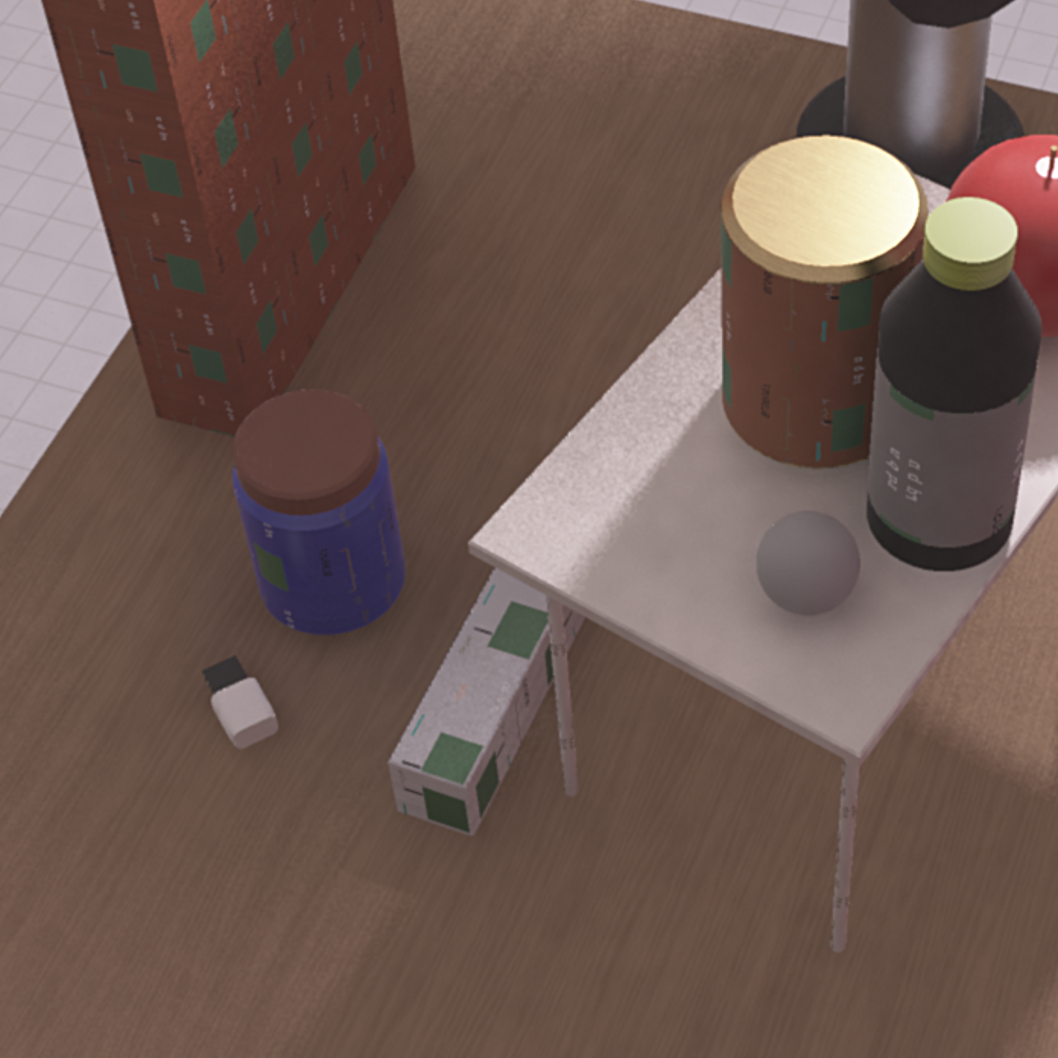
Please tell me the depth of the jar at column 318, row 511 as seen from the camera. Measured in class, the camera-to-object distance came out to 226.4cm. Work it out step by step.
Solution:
Distance from the camera ≈ 226.4 cm (your figure)
So the depth is 226.4 cm.
